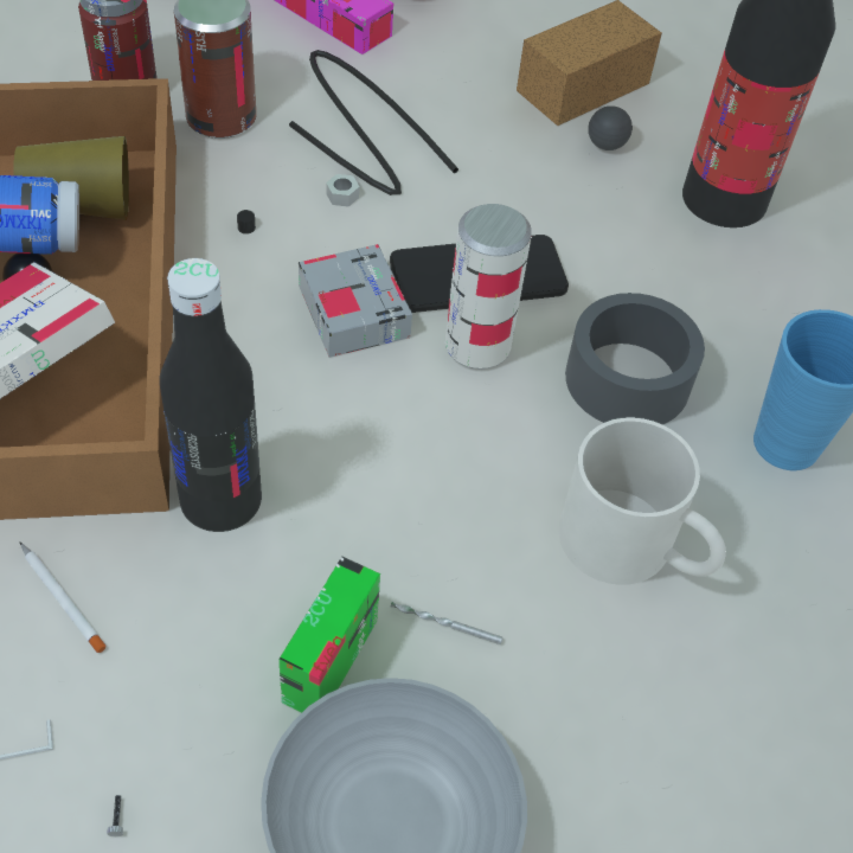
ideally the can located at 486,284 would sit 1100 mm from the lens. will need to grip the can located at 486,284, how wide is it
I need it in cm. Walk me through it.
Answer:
Depth: about 92.1 cm
Opposite edges: (453, 280), (520, 291)
Apparent size = sqrt((520 - 453)^2 + (291 - 280)^2) = 68 px
Focal length: about 1240 px
Actual size = depth * apparent size / focal length = 92.1 * 68 / 1240 = 5.1 cm
